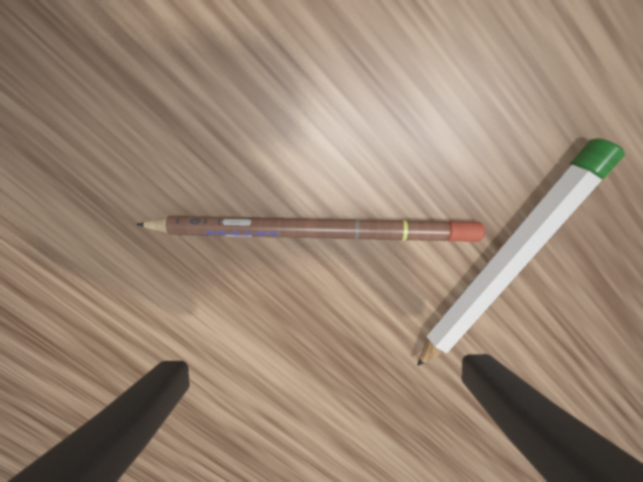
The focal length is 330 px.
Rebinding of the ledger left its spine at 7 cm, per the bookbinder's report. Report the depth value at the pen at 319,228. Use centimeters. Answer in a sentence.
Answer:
The pen at 319,228 is at a depth of 11.4 cm.
